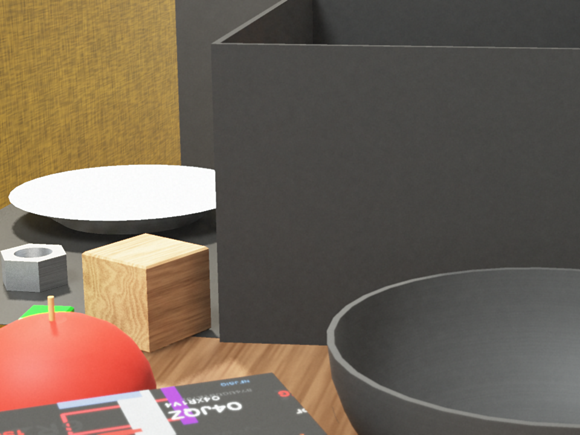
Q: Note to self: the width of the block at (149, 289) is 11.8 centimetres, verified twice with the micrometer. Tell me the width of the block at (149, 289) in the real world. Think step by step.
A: Physical size = 11.8 cm (from the question)
There's nothing to calculate: the width is 11.8 cm.
